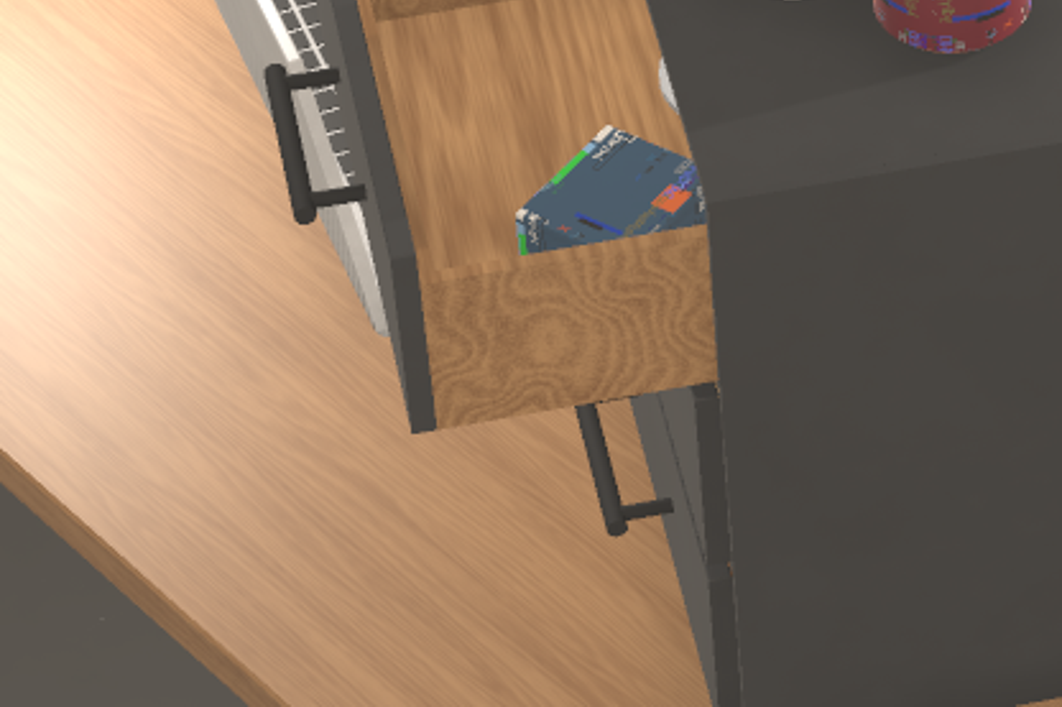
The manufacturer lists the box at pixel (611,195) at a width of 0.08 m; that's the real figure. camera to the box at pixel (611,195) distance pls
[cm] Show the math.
Physical span = 8.0 cm (given)
Endpoints: (535, 195), (693, 168)
Span in pixels = sqrt((693 - 535)^2 + (195 - 168)^2) = 160 px
Focal length ≈ 5430 px
Distance from the camera = focal length * physical span / span in pixels = 5430 * 8.0 / 160 = 271.5 cm
